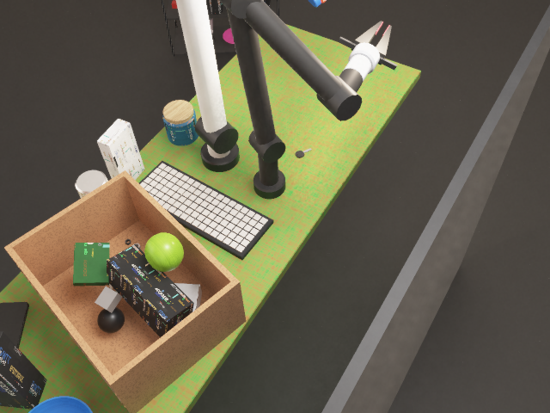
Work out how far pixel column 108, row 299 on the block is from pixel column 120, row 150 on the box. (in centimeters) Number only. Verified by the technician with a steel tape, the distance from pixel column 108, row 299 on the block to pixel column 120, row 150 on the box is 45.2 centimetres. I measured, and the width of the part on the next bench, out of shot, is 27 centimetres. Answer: 45.2
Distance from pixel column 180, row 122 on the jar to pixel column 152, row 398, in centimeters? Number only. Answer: 80.8
